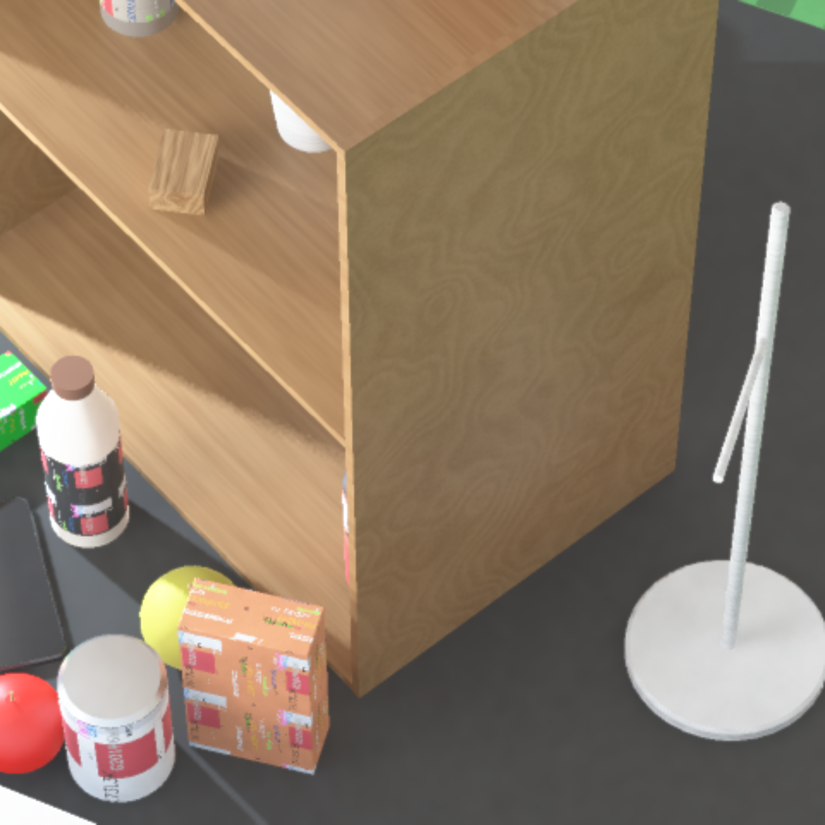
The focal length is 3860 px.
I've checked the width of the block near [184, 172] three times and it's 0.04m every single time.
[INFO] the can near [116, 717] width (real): 0.07m.
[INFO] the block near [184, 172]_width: 0.04m.
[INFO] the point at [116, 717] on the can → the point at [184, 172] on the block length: 0.37m.
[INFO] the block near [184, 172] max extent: 0.06m.
